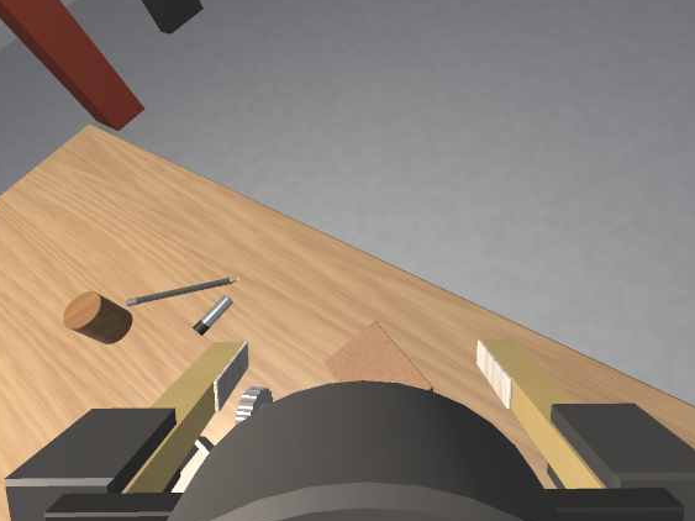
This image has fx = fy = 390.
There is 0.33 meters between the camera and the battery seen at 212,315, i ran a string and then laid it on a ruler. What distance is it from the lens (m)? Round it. The stated value is 0.33 meters.
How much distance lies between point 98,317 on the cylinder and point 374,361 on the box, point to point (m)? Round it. Straight line: 0.23 meters.
